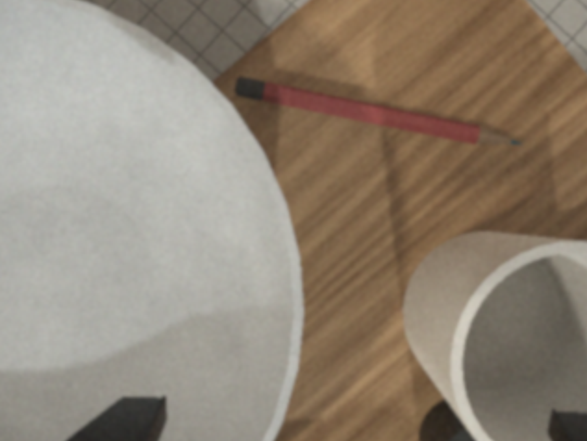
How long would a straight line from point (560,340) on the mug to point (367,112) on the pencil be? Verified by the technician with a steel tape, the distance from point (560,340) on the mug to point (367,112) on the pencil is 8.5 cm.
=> 8.5 cm
